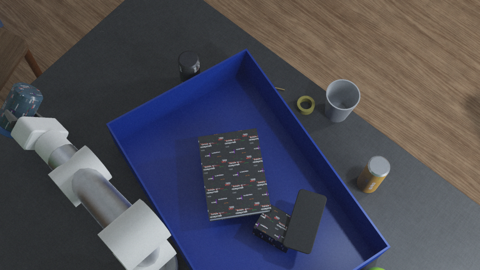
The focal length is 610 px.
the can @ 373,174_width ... 0.05m.
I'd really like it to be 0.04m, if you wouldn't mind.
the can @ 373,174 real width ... 0.05m.
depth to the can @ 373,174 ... 1.42m.
